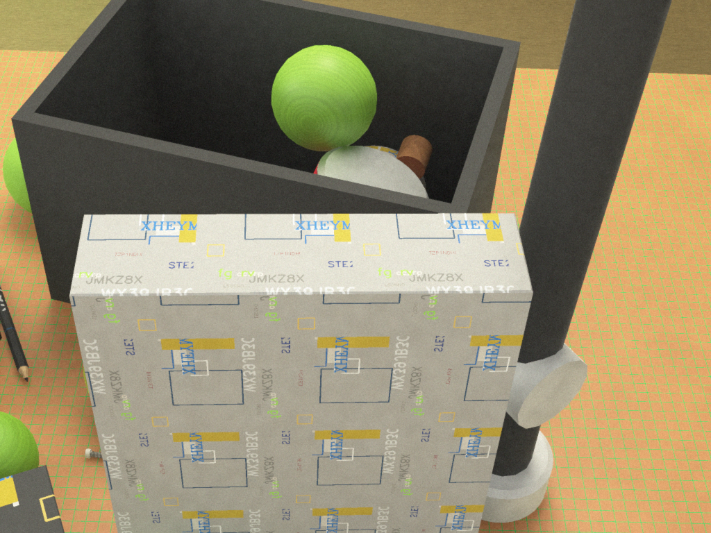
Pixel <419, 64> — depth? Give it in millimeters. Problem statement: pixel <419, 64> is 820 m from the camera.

820 m can't be right. It looks like about 824 millimetres.

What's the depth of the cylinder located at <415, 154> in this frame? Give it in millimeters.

823 millimetres

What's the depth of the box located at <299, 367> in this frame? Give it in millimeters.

517 millimetres

